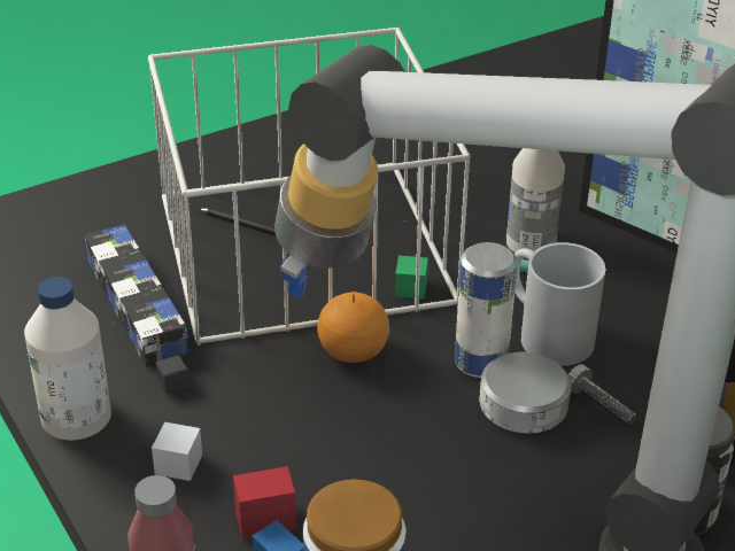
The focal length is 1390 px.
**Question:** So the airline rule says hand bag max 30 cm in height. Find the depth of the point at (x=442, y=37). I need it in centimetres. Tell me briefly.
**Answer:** The point at (x=442, y=37) has a depth from the camera of 357.7 cm.

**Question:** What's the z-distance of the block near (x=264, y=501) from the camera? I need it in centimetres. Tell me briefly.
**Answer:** The distance from the camera to the block near (x=264, y=501) is 118.5 cm.

